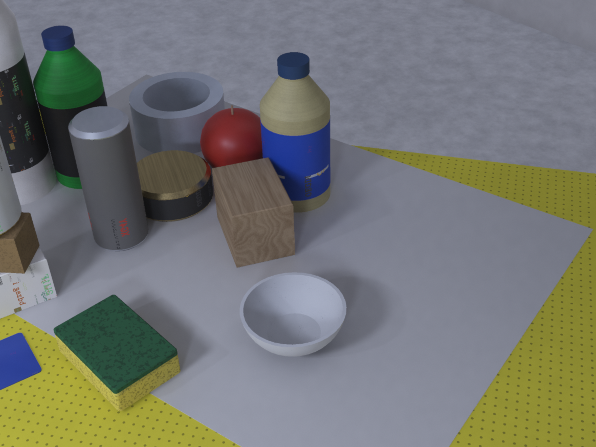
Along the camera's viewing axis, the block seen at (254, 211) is 0.74 m out.
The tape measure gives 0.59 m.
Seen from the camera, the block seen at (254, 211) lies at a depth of 0.59 m.
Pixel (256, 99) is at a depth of 2.26 m.
